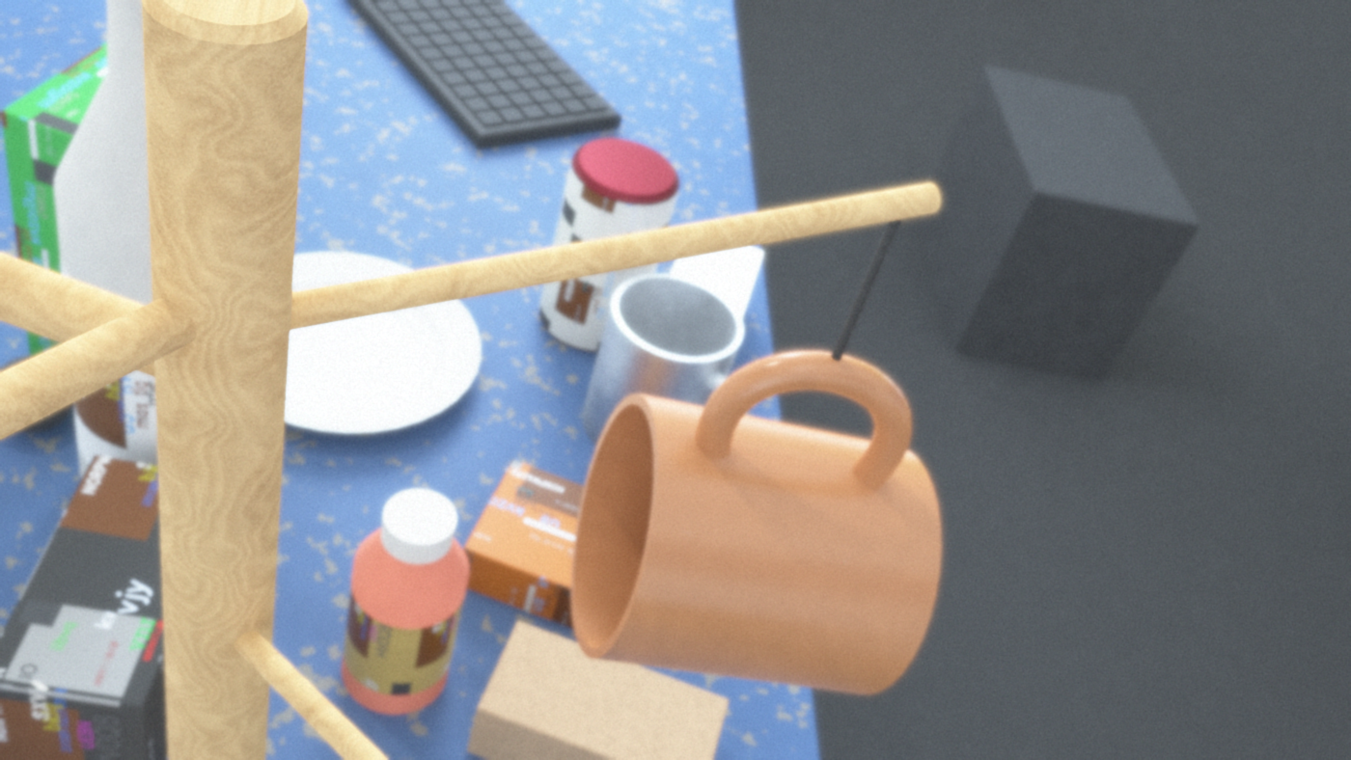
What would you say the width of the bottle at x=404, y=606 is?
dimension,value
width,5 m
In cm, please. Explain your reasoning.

5 m can't be right, so I'll go by the picture.
Depth: about 54.3 cm
Opposite edges: (350, 590), (460, 612)
Apparent size = sqrt((460 - 350)^2 + (612 - 590)^2) = 112 px
Focal length: about 1260 px
Real size = depth * apparent size / focal length = 54.3 * 112 / 1260 = 4.8 cm
